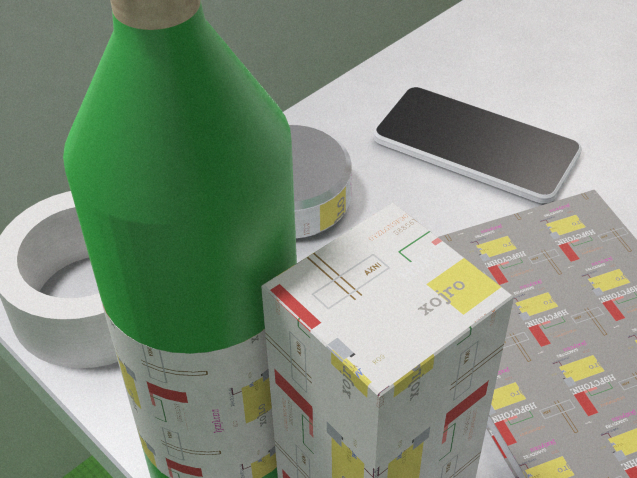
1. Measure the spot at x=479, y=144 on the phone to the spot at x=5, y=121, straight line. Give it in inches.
20.6
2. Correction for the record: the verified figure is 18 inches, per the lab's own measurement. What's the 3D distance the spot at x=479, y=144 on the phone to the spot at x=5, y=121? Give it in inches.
18
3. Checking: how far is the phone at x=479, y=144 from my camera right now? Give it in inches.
24.4
